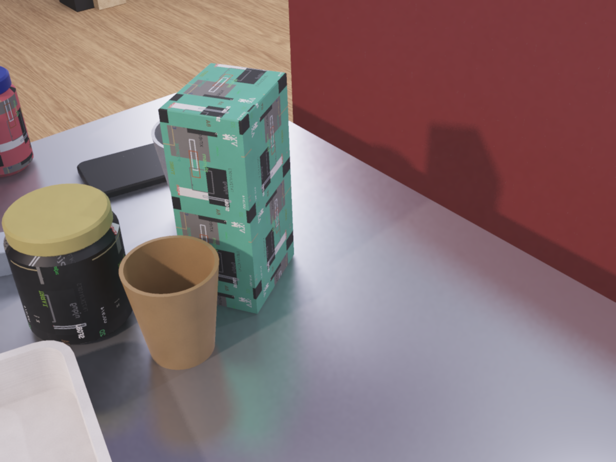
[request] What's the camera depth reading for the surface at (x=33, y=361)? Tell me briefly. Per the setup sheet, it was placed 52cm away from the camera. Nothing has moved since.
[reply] The answer is 52cm.
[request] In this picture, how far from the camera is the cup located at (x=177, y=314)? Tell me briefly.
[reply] The depth is 51.7cm.
